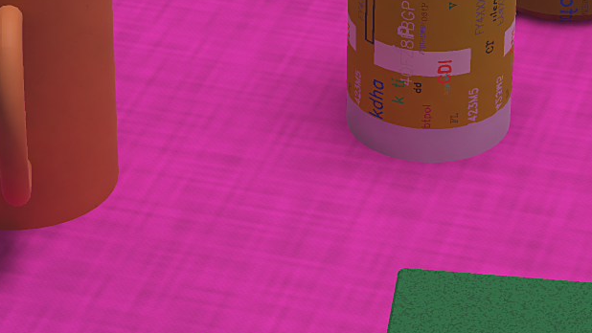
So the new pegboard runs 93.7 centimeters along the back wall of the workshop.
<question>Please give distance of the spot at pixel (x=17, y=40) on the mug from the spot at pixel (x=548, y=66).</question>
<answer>25.7 centimeters.</answer>
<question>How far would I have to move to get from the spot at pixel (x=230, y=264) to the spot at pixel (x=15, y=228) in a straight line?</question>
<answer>8.1 centimeters.</answer>
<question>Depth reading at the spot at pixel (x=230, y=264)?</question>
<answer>99.2 centimeters.</answer>
